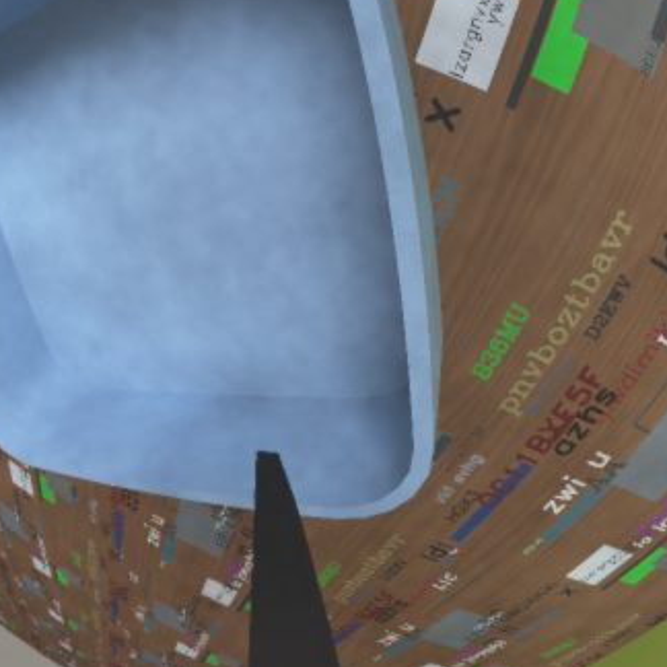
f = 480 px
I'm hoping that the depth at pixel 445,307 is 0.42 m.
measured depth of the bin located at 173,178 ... 0.226 m
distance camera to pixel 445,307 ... 0.233 m
